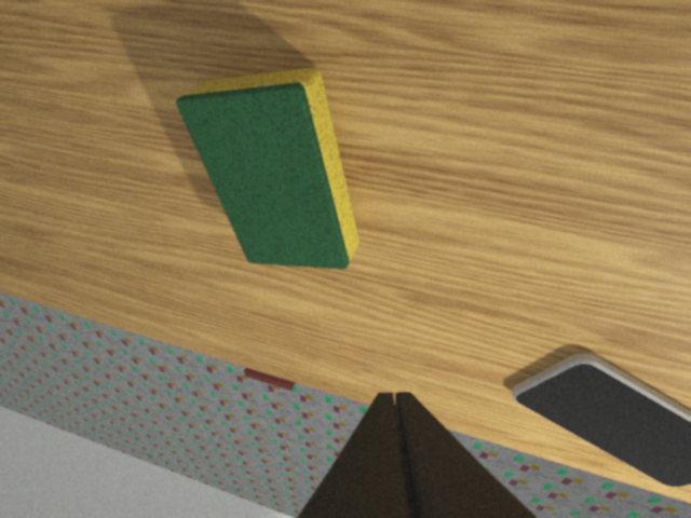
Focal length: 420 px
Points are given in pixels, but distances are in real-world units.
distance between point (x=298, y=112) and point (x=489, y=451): 232 centimetres
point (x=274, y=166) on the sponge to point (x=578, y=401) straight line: 25 centimetres
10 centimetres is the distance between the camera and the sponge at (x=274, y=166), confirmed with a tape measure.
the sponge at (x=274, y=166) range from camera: 10 centimetres
